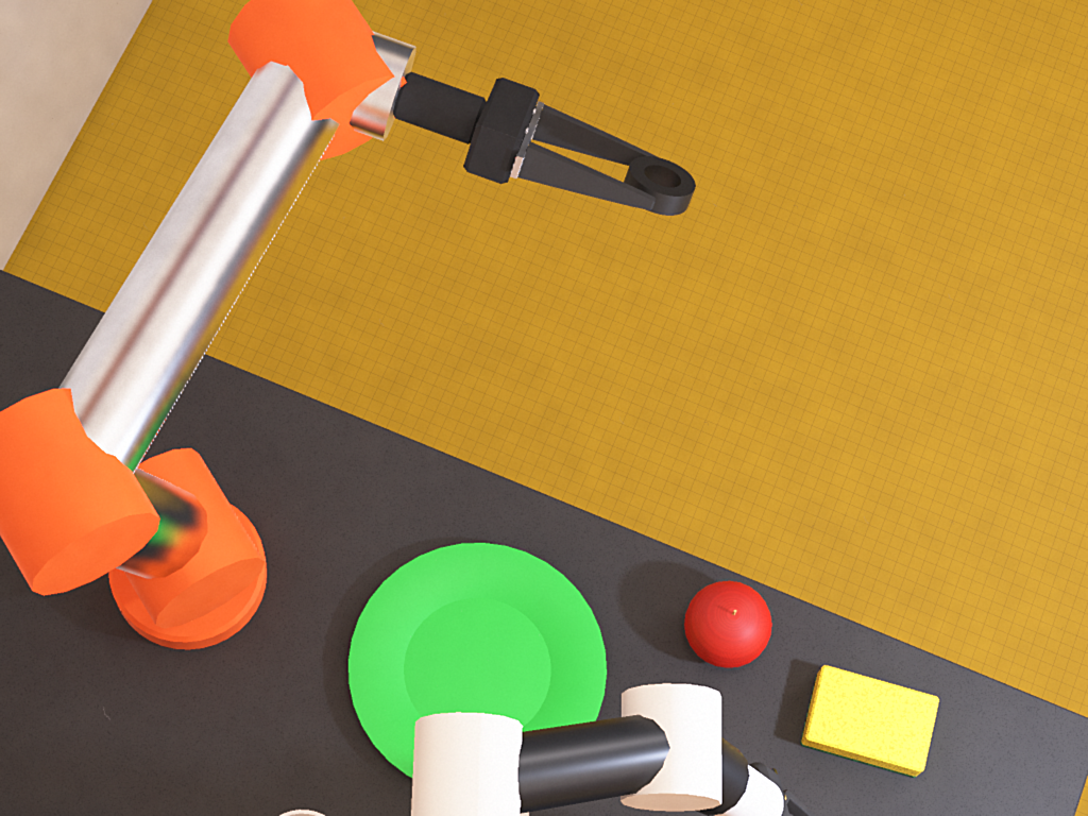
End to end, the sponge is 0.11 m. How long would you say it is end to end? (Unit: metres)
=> 0.11
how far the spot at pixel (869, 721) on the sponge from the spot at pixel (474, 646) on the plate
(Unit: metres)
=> 0.36
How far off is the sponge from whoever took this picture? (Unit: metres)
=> 1.96
